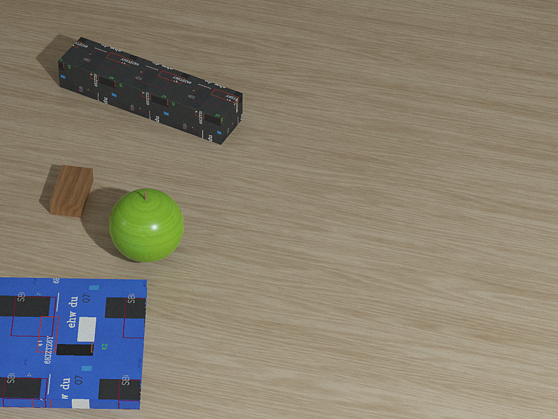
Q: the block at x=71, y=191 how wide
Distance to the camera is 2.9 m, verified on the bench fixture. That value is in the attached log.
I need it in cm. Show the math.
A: Distance ≈ 290.0 cm (given)
Edge pixels: (55, 186), (87, 196)
Apparent size = √((87 - 55)² + (196 - 186)²) = 34 px
Focal length ≈ 2080 px
Physical size = distance × apparent size / focal length = 290.0 × 34 / 2080 = 4.7 cm
